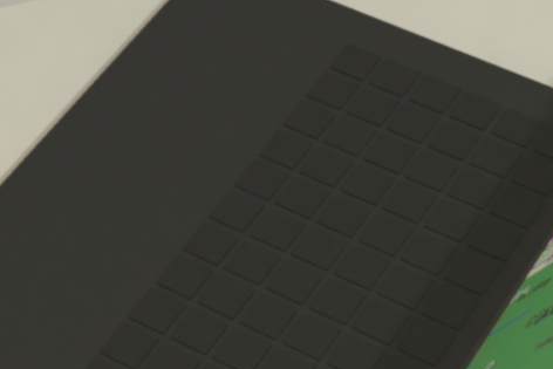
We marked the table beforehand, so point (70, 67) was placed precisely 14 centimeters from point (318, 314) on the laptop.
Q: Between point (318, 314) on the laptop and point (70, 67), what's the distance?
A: 14 centimeters.
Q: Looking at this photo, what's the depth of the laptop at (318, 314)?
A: 54.6 centimeters.
